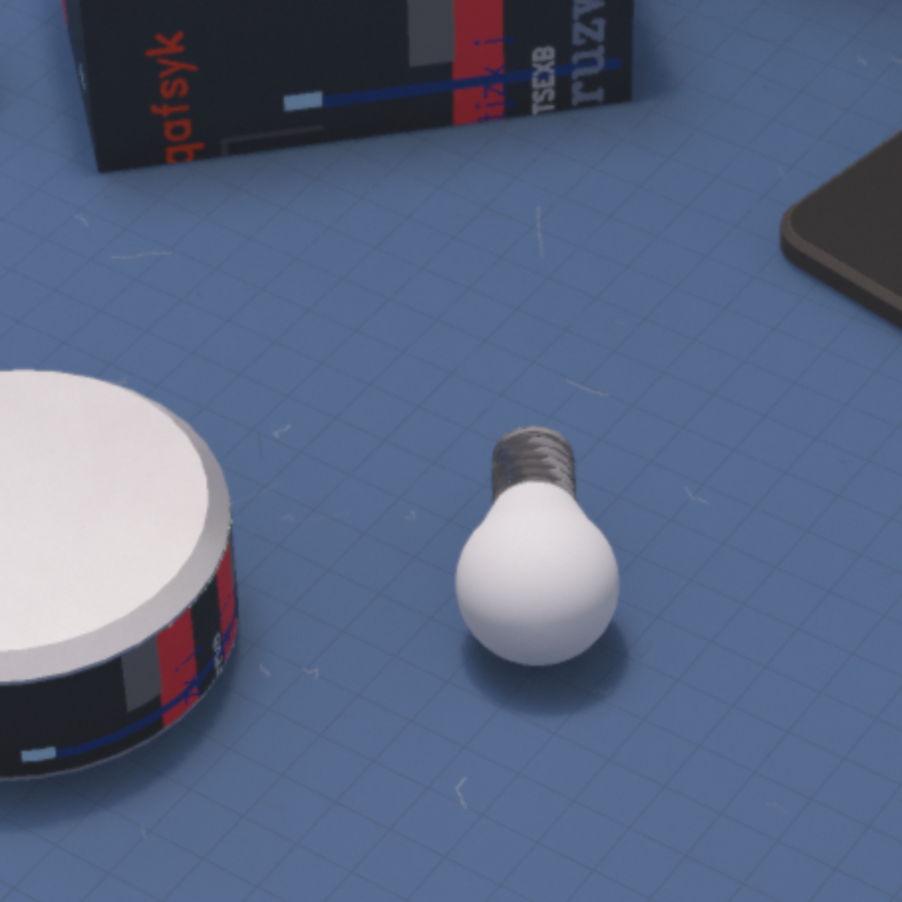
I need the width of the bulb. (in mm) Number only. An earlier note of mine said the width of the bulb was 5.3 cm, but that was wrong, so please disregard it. 28
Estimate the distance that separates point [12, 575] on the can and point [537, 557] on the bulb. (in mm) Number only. 98
